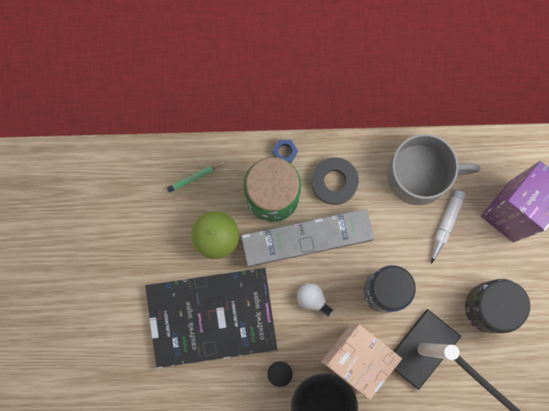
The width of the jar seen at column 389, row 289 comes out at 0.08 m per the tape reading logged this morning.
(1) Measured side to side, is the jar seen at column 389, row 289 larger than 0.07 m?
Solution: Yes.
